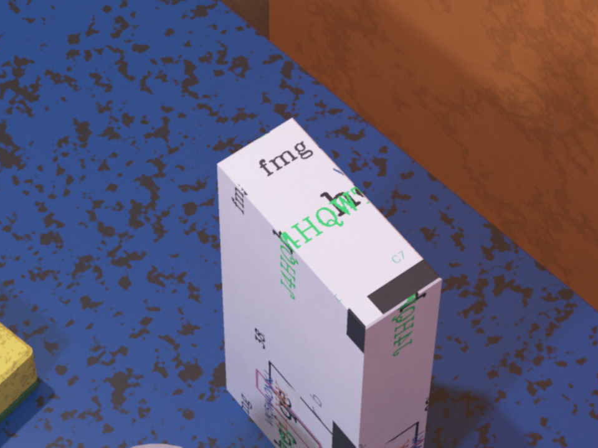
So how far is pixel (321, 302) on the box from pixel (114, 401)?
19.7 cm

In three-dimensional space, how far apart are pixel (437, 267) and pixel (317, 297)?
21.4 cm

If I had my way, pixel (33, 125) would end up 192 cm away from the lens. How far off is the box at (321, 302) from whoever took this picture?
88.9 cm

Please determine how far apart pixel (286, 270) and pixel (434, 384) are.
18 cm

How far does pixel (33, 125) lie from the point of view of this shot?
113.8 cm

